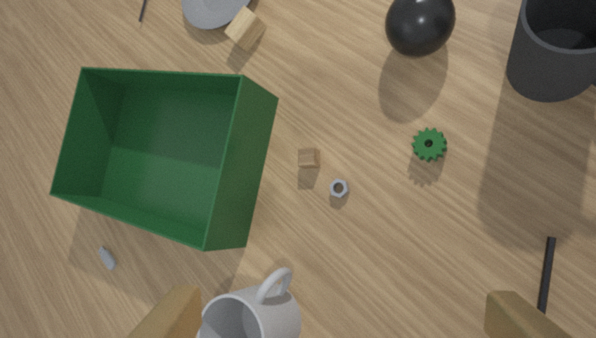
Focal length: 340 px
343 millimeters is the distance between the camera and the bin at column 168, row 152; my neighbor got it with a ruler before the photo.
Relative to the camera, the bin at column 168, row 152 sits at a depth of 343 millimeters.
